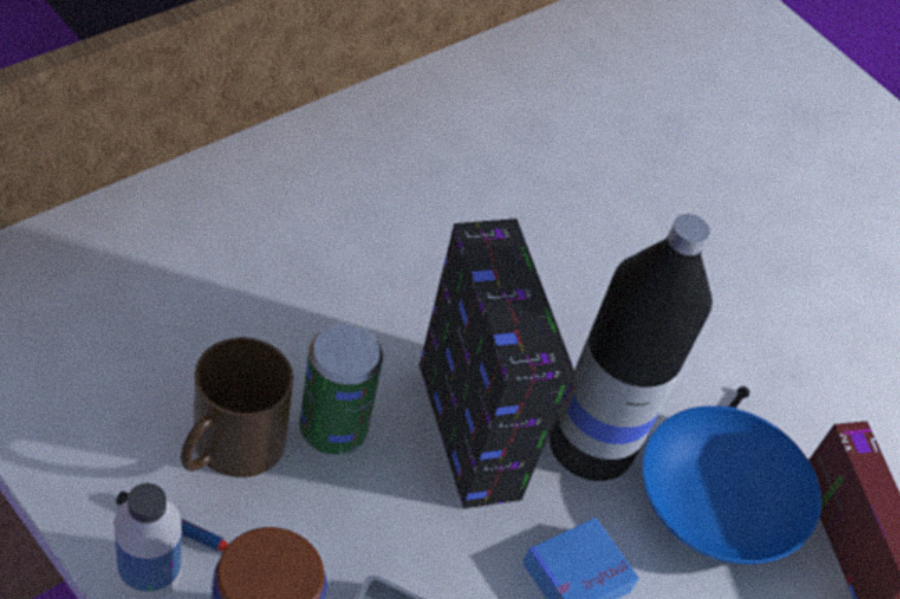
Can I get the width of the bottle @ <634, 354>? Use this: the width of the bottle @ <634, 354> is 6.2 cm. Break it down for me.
Physical size ~ 6.2 cm (from the question)
There's nothing to calculate: the width is 6.2 cm.
